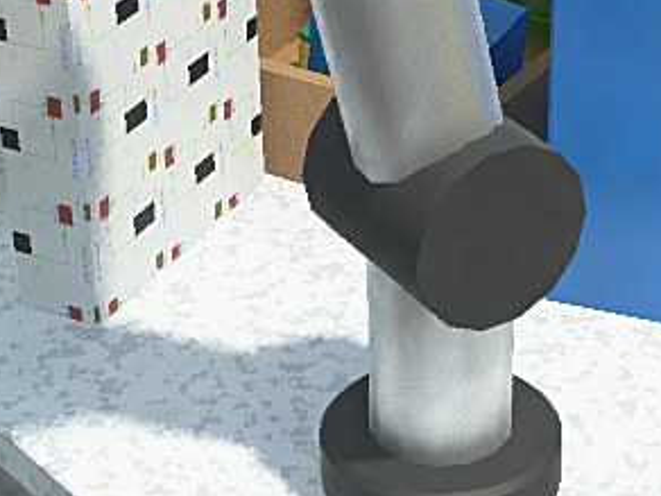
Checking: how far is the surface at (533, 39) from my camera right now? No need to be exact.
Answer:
146 centimeters
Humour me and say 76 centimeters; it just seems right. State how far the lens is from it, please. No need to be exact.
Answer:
146 centimeters
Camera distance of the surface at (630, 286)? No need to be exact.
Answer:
114 centimeters
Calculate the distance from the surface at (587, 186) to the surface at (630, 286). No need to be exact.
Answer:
7 centimeters
